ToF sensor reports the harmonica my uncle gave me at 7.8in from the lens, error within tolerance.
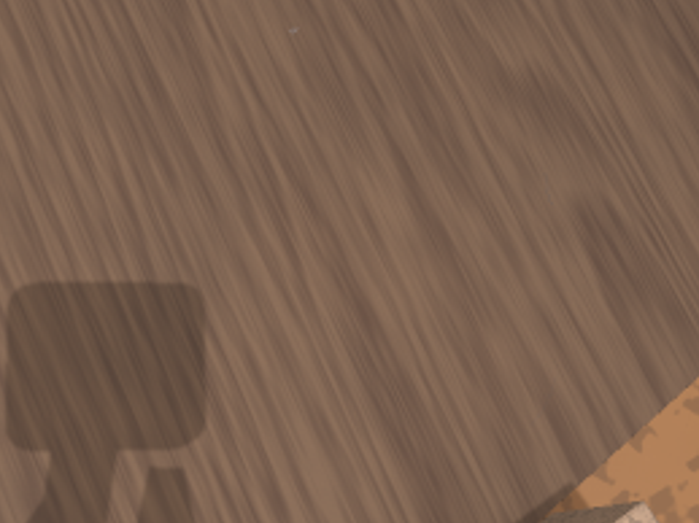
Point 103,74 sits 12.7in from the camera.
